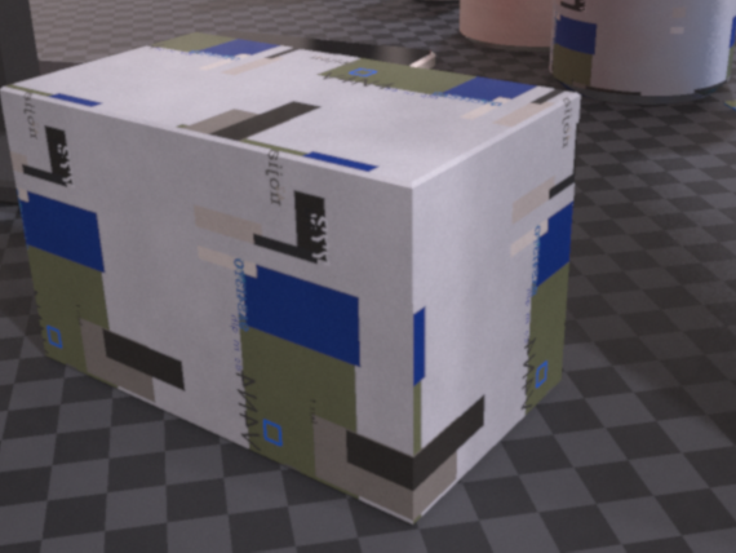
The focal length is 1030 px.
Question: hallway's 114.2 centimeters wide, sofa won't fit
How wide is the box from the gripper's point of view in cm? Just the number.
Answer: 14.4

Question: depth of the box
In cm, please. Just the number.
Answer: 21.3

